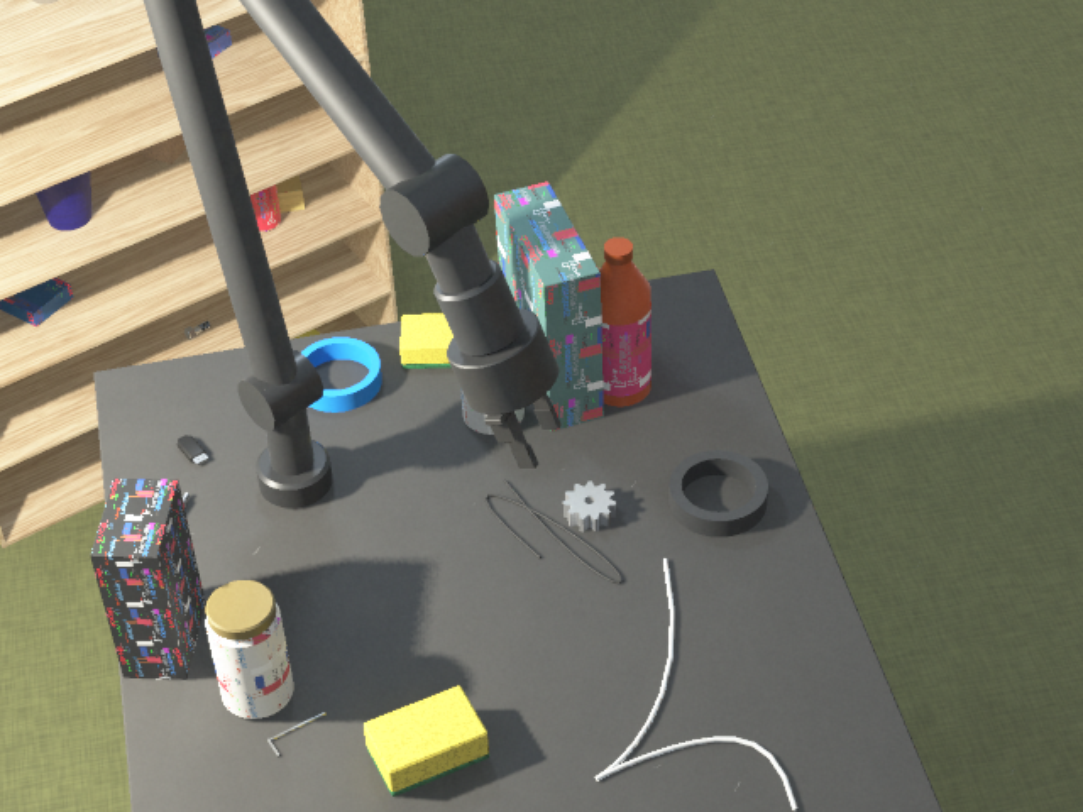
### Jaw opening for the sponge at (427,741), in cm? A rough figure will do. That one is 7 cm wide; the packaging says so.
7 cm.

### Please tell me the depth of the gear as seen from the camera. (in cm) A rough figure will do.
212 cm.

